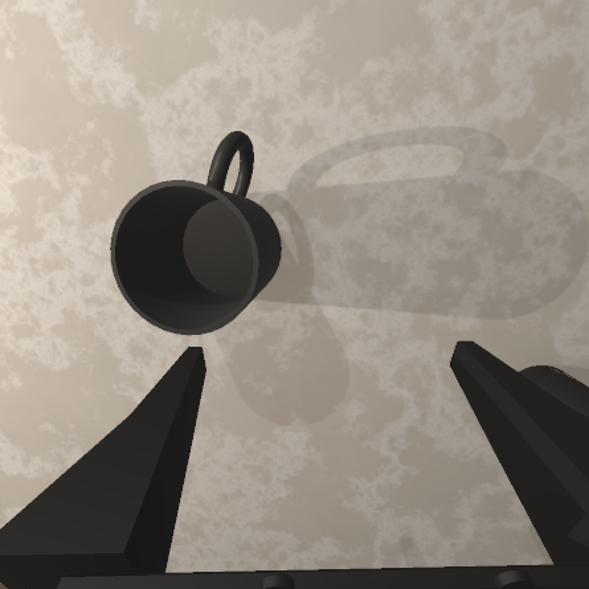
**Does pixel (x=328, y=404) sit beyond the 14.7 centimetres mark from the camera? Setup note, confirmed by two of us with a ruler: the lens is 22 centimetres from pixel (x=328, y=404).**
yes

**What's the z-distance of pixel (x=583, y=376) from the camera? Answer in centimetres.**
20.1

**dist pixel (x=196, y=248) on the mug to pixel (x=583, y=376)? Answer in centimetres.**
24.3

